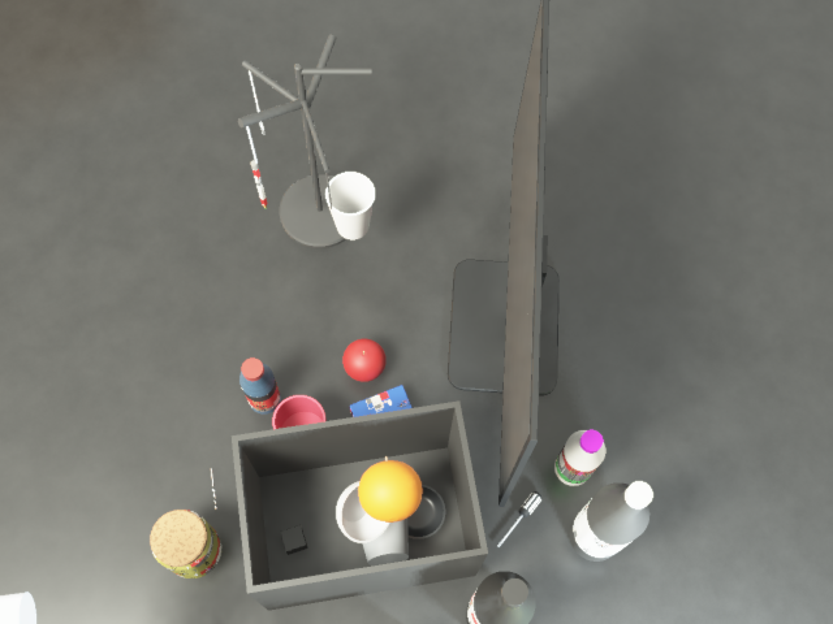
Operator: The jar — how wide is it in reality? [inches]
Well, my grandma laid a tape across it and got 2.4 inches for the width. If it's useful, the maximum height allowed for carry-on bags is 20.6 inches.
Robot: 2.4 inches
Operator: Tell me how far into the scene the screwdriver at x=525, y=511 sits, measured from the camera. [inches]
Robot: 46.8 inches.
